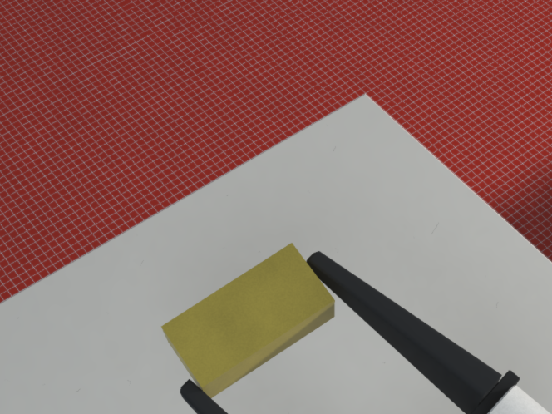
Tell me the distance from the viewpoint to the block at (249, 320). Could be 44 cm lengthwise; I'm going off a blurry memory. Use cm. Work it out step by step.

Physical size: about 7.1 cm
Opposite edges: (183, 364), (316, 276)
Size in pixels = sqrt((316 - 183)^2 + (364 - 276)^2) = 159 px
Focal length: about 1060 px
Distance = focal length * physical size / size in pixels = 1060 * 7.1 / 159 = 47.3 cm
